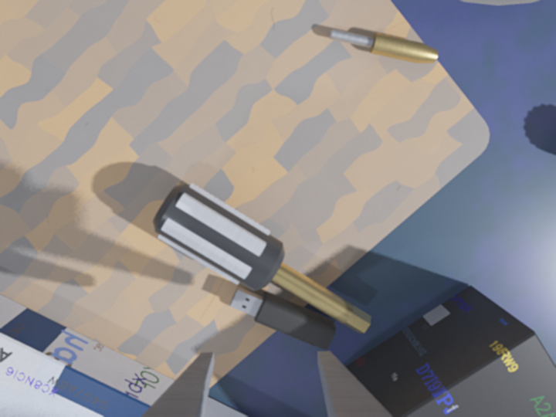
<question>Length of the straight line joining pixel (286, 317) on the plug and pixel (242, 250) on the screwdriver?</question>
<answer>approx. 3.9 centimetres</answer>
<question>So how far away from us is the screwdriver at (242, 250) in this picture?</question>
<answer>approx. 17.3 centimetres</answer>
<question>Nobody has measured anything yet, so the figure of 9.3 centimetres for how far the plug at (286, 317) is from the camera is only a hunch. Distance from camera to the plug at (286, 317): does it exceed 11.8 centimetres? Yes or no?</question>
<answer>yes</answer>
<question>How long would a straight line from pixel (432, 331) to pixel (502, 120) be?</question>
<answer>approx. 9.7 centimetres</answer>
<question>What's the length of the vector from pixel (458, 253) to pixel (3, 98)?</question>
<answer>approx. 20.7 centimetres</answer>
